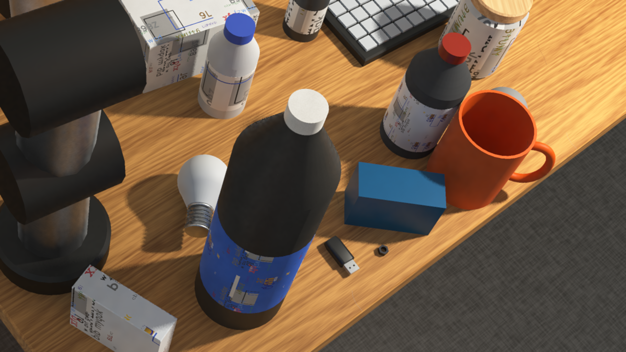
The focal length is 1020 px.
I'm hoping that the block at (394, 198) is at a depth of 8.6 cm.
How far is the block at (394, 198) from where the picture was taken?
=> approx. 102 cm
